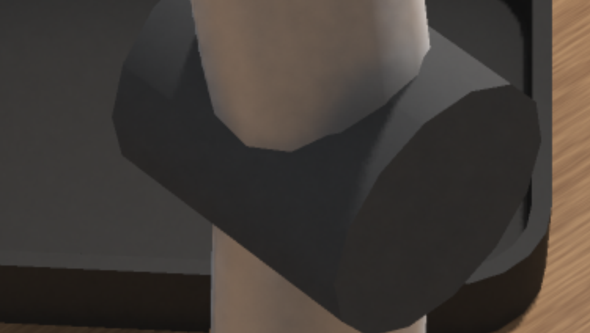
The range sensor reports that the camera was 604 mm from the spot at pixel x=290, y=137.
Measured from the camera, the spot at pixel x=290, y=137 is 604 mm away.
